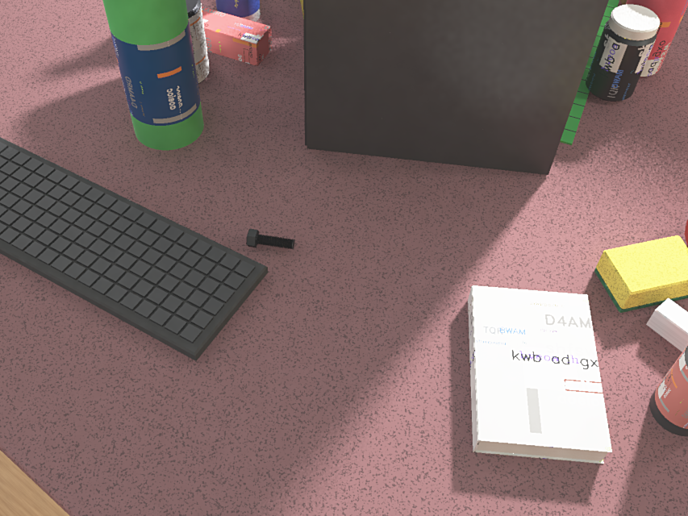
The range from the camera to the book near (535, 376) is 71.9 centimetres.
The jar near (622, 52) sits 95.1 centimetres from the camera.
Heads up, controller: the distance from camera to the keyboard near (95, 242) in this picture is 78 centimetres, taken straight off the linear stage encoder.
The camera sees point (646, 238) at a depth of 83 centimetres.
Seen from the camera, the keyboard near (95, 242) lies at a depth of 78 centimetres.
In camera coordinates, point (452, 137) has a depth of 85.7 centimetres.
